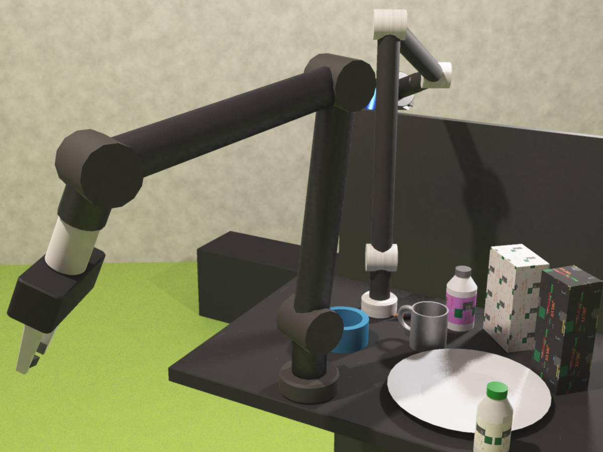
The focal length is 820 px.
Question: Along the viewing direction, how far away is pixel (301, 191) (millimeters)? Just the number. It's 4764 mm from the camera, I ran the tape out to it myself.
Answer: 4764

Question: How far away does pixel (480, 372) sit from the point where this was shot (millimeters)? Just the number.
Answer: 1671

